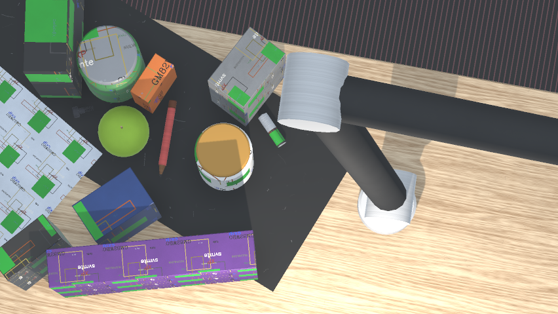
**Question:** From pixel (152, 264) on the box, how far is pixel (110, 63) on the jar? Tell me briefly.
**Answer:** Estimated: 0.9 feet.

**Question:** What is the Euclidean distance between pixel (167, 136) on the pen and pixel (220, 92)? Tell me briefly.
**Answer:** Estimated: 0.5 feet.

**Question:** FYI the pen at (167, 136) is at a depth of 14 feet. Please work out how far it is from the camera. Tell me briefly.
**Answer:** Based on your figure, 14 feet.

